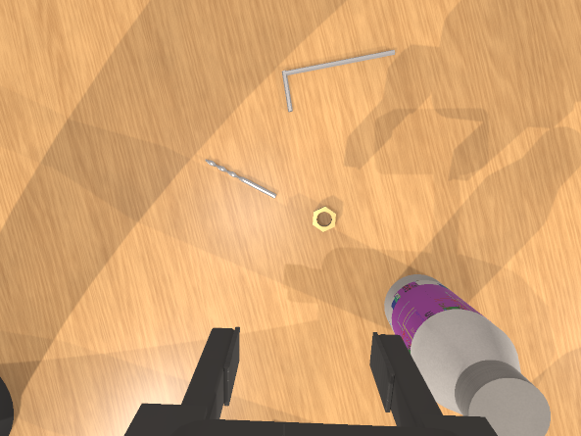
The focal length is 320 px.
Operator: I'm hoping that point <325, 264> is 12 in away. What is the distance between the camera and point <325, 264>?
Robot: Approximately 9.6 in.
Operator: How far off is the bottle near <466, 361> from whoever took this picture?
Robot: Approximately 5.7 in.
